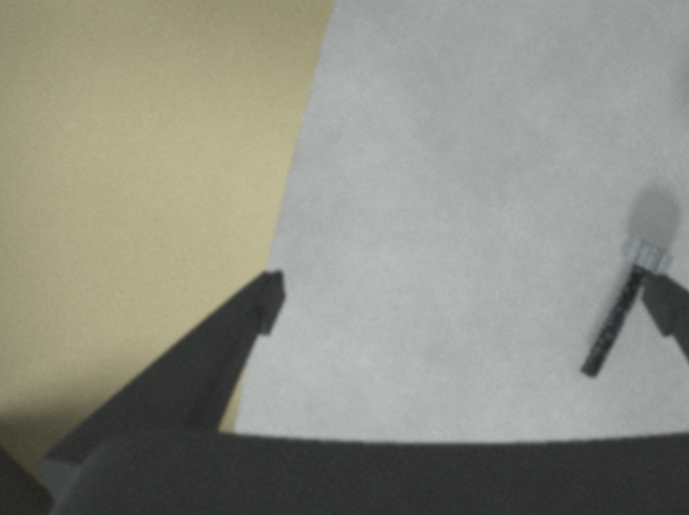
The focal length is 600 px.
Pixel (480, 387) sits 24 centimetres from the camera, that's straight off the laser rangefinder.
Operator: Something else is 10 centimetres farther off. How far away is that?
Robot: 34 centimetres.
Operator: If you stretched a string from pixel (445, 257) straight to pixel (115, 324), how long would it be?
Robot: About 128.4 centimetres.
